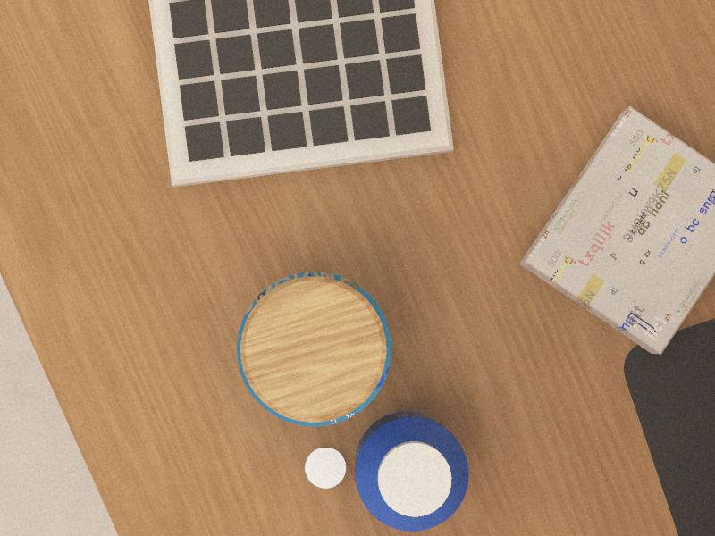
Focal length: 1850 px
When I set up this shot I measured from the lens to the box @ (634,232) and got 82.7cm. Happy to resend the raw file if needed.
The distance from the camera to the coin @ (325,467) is 84.9cm.
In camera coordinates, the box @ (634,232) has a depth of 82.7cm.
